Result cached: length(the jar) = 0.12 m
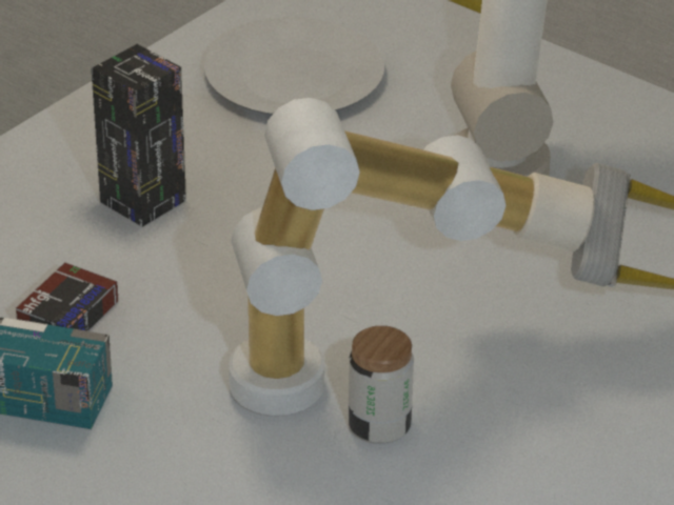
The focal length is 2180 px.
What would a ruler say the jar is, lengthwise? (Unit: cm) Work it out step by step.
Real span = 12.0 cm, as given
So the length is 12.0 cm.
